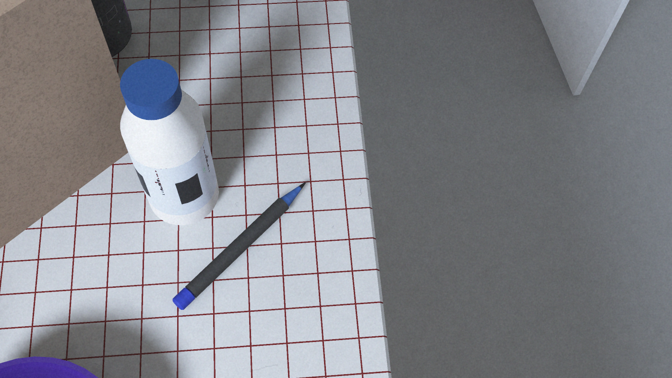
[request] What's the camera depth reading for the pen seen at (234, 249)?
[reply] 506 mm
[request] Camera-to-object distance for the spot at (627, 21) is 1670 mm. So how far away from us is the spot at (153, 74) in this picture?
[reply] 422 mm
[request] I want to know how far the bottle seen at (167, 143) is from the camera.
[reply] 439 mm
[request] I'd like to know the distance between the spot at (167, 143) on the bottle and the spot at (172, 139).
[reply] 4 mm
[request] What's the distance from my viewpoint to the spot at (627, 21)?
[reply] 1670 mm
